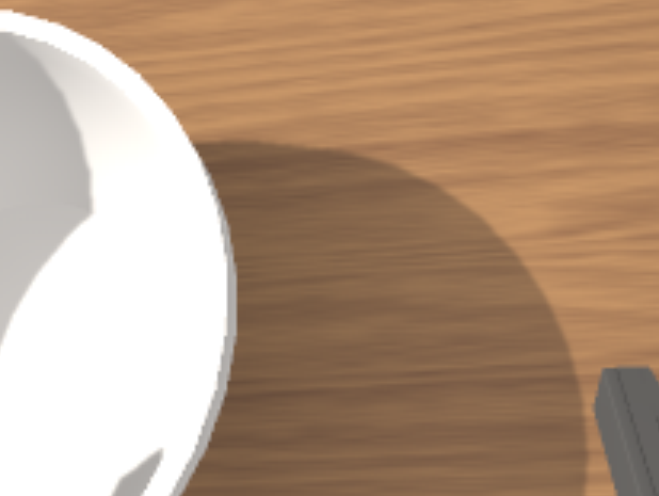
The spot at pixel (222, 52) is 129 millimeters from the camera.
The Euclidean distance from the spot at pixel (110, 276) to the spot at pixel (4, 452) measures 24 millimeters.
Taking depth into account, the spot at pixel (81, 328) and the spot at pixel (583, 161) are 65 millimeters apart.
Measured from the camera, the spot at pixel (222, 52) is 129 millimeters away.
